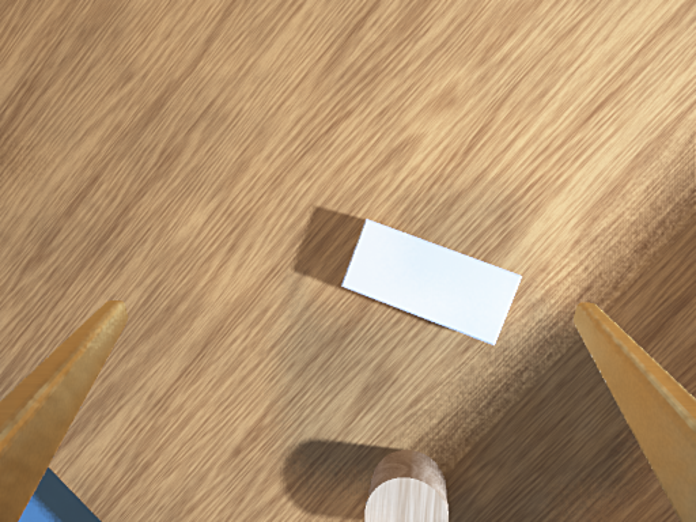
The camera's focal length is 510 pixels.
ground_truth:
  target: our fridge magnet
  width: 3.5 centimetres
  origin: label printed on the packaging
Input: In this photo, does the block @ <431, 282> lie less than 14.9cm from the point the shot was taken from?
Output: No.
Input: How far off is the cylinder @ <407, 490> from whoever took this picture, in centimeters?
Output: 21.8cm.
